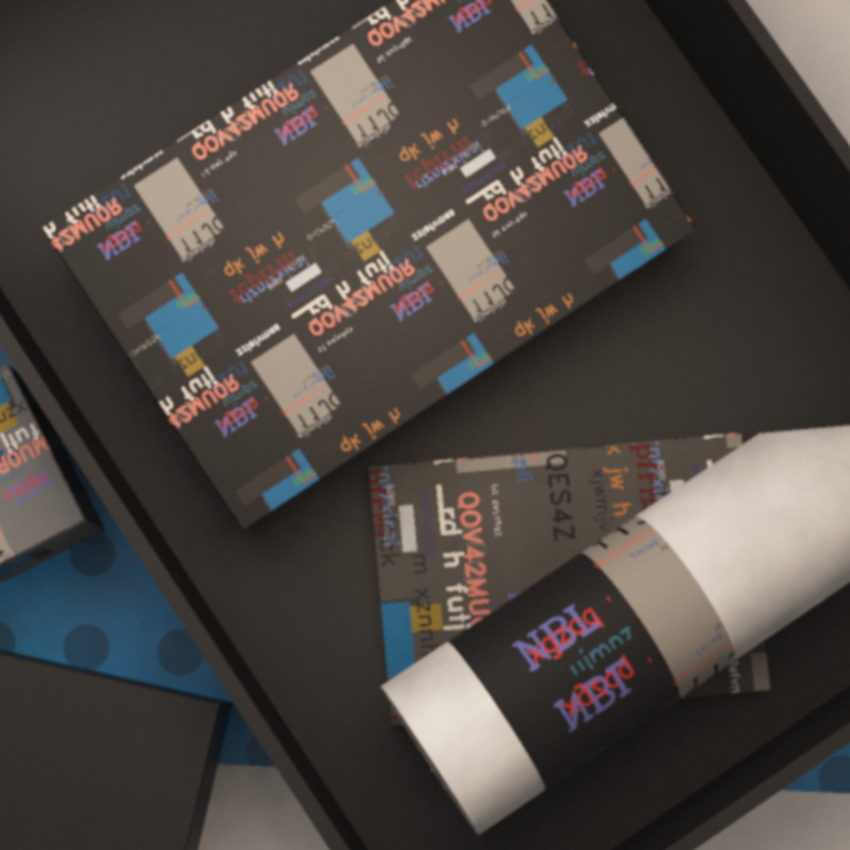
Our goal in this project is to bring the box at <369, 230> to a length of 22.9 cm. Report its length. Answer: 28.1 cm
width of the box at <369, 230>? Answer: 18.3 cm
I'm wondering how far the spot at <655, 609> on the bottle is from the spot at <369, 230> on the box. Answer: 24.3 cm
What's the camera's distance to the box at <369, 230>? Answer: 103.3 cm
